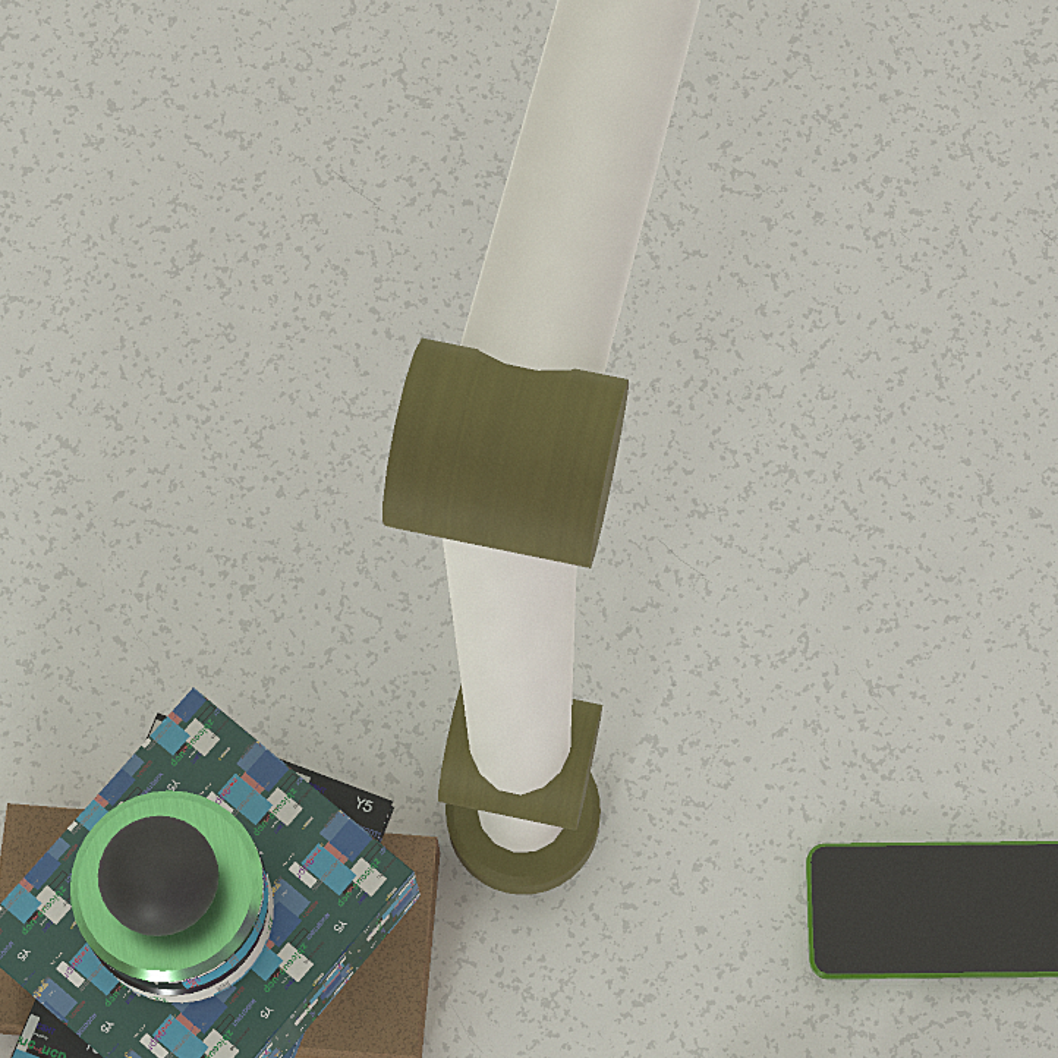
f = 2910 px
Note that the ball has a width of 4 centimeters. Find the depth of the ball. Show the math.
True size = 4.0 cm, as given
Opposite edges: (116, 918), (200, 834)
Apparent size = sqrt((200 - 116)^2 + (918 - 834)^2) = 119 px
Depth = focal length * true size / apparent size = 2910 * 4.0 / 119 = 97.8 cm
